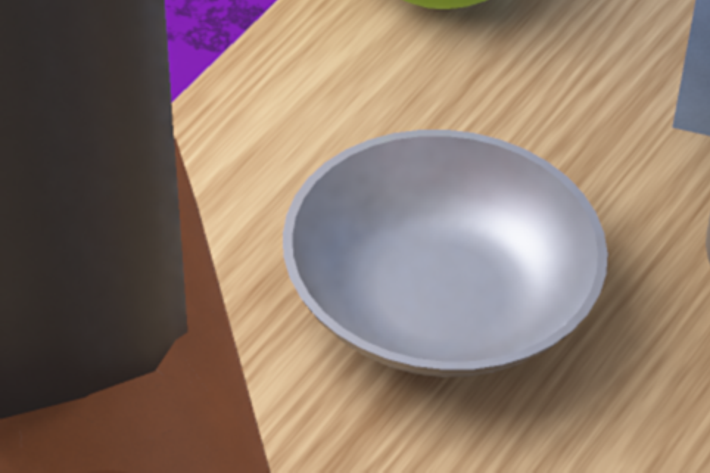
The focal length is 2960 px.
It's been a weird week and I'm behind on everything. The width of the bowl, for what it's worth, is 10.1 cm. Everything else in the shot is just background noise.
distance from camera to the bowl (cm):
95.1
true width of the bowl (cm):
10.1
